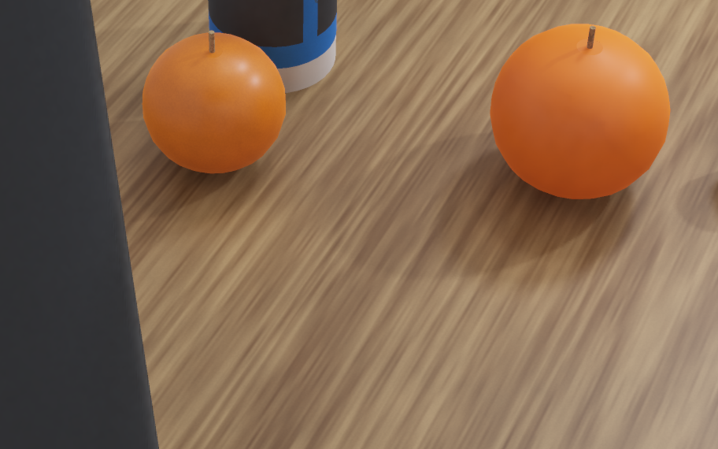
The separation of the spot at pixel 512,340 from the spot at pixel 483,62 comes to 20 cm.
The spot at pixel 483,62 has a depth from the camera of 89 cm.
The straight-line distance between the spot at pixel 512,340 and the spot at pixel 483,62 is 20 cm.
